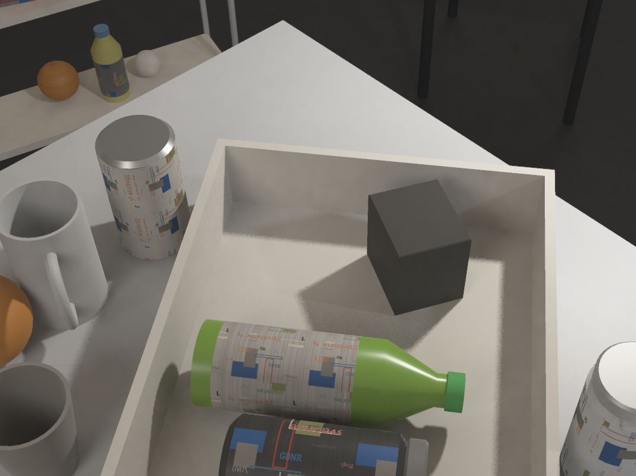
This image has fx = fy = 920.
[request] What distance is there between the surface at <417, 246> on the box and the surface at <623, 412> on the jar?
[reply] In the real scene, the surface at <417, 246> on the box and the surface at <623, 412> on the jar are separated by 0.22 m, point to point.
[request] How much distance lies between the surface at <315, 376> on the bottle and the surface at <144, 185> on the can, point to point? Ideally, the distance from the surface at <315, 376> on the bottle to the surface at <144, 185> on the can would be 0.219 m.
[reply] The segment joining the surface at <315, 376> on the bottle and the surface at <144, 185> on the can has a length of 0.221 m.
